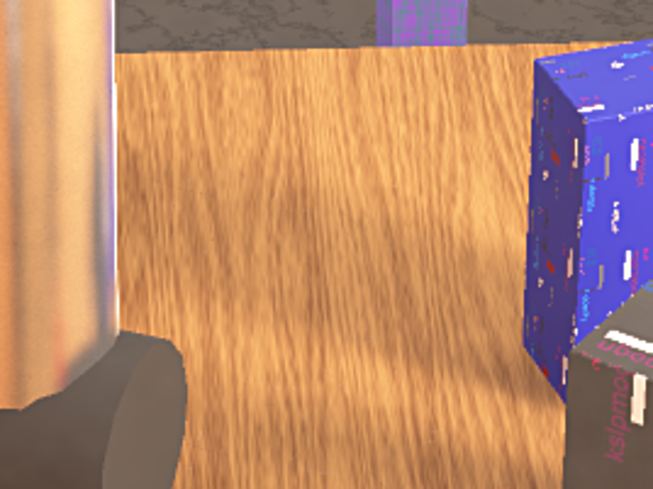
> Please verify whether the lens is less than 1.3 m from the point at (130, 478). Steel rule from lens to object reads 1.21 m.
yes
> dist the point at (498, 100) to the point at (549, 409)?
0.27 m
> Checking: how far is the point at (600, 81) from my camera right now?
1.47 m
